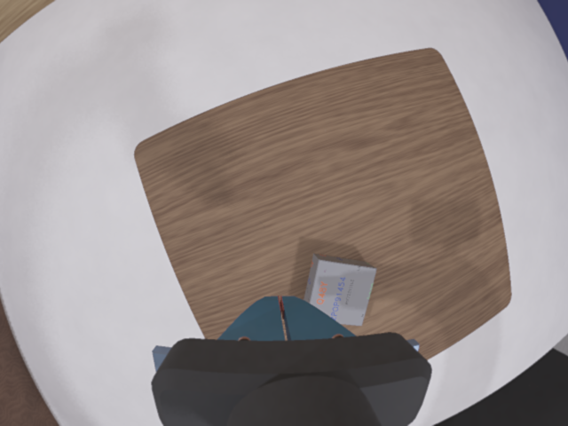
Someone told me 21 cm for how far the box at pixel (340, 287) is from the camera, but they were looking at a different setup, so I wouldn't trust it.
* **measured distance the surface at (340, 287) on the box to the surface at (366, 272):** 3 cm.
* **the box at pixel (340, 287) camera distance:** 25 cm.
